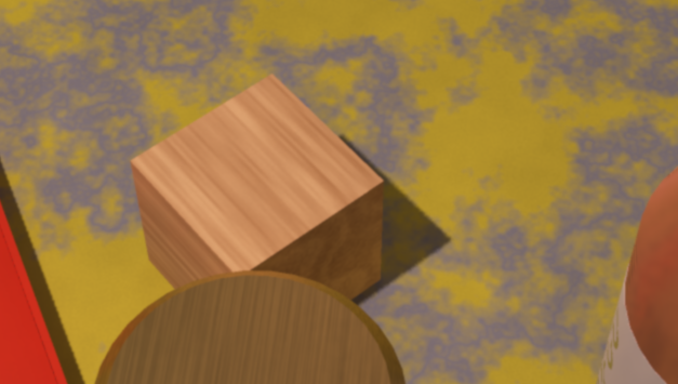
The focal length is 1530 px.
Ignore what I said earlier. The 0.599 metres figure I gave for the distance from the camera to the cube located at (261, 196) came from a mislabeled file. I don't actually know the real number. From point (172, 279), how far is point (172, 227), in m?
0.036 metres

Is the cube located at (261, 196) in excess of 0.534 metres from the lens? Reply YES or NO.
NO

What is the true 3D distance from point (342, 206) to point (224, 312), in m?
0.094 metres

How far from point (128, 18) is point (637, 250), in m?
0.281 metres

